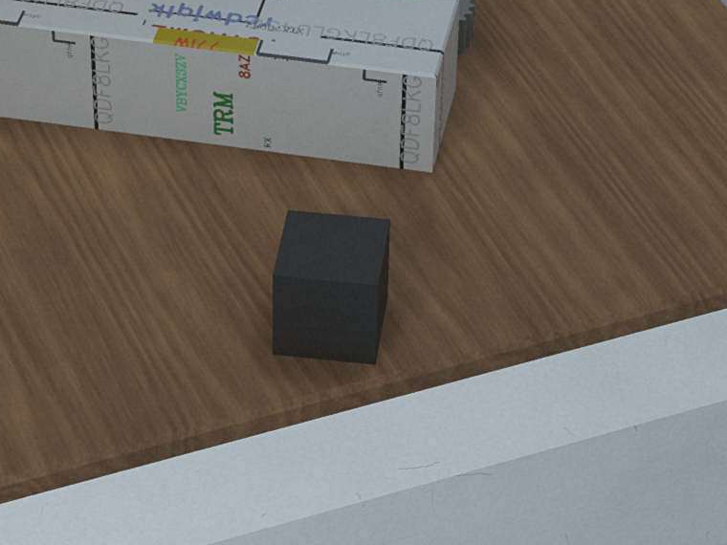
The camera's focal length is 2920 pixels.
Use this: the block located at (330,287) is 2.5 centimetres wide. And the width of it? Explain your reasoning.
Physical size = 2.5 cm, as given
So the width is 2.5 cm.
